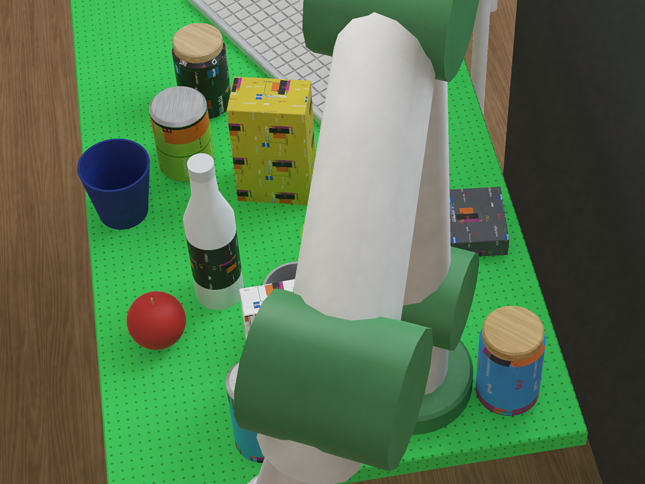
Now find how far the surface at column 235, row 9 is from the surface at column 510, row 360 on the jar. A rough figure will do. I'd say 78 cm.
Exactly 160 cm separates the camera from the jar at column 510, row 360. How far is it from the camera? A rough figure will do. 160 cm, as you mentioned.
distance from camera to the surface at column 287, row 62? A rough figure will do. The camera is 206 cm from the surface at column 287, row 62.
